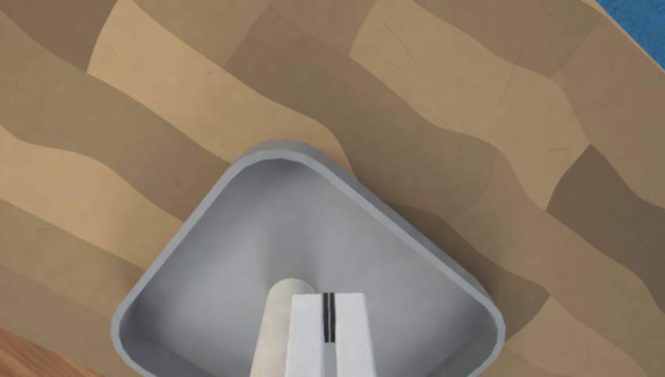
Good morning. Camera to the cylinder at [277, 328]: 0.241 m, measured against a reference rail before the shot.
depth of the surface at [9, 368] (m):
0.325
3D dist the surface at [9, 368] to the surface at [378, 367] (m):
0.32
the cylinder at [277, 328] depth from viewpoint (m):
0.241
